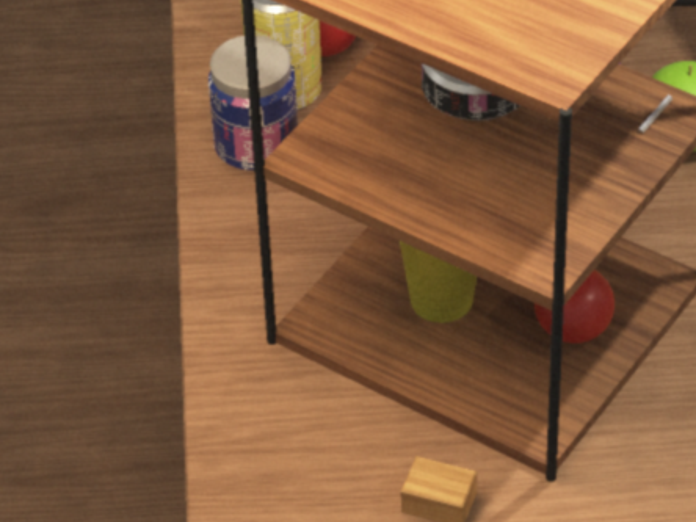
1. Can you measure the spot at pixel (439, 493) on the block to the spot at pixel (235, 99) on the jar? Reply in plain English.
Around 0.42 m, point to point.
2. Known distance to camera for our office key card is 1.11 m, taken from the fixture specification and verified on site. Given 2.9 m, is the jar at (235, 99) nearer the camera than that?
yes
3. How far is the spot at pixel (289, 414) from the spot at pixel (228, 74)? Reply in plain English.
The distance is about 0.31 m.
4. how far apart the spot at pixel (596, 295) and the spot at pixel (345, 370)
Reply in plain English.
About 0.21 m apart.
